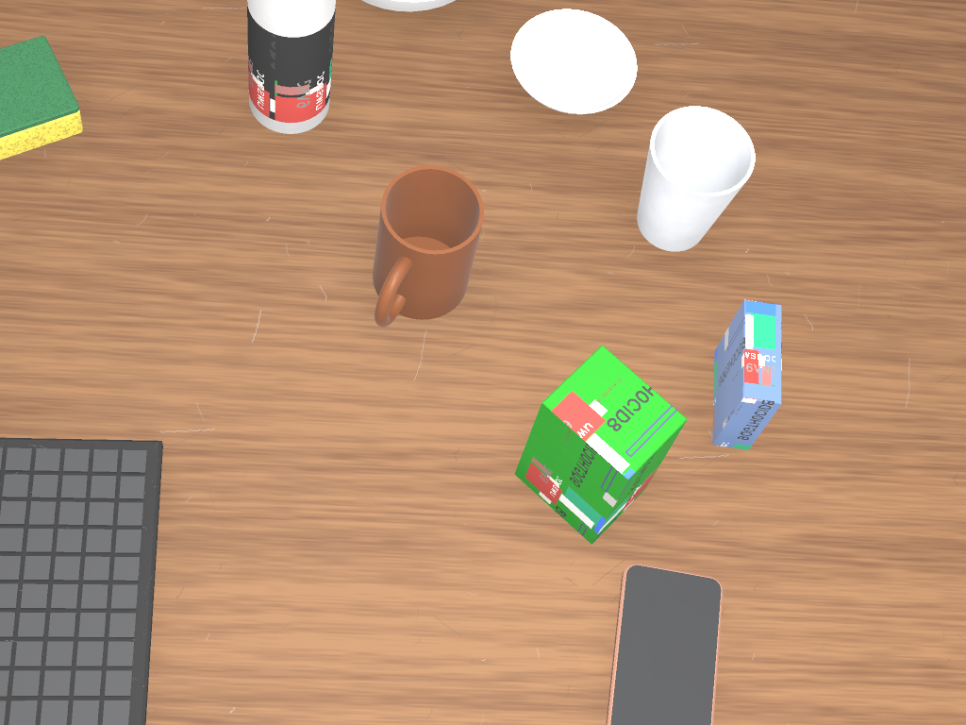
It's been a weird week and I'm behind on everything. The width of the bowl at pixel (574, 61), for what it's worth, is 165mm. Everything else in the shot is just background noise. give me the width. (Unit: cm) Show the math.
True size = 16.5 cm (as stated)
There's nothing to calculate: the width is 16.5 cm.
